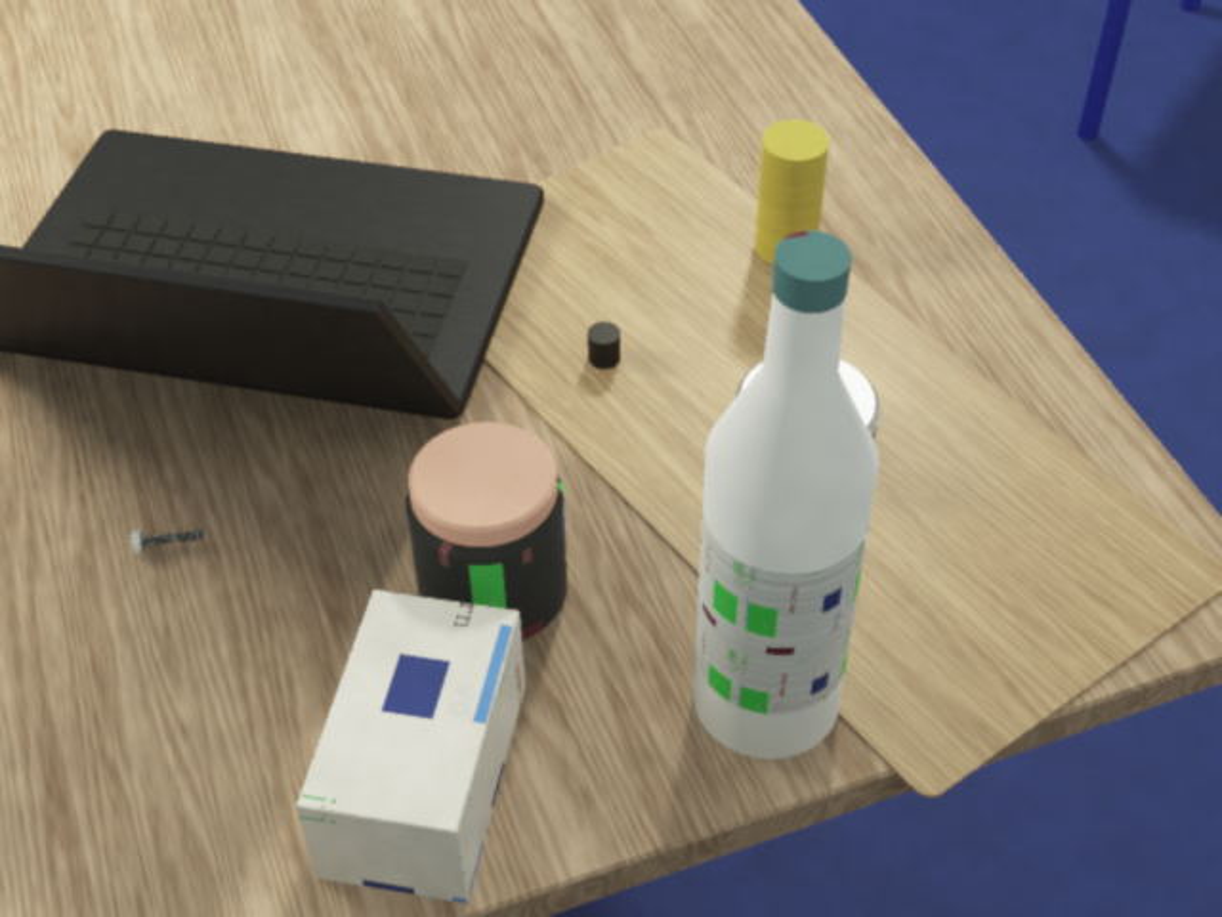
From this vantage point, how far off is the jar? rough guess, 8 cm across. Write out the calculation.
Real size ≈ 7.8 cm
Edges: (410, 535), (563, 528)
Apparent size = √((563 - 410)² + (535 - 528)²) = 153 px
Focal length ≈ 1670 px
Distance = focal length × real size / apparent size = 1670 × 7.8 / 153 = 85.1 cm
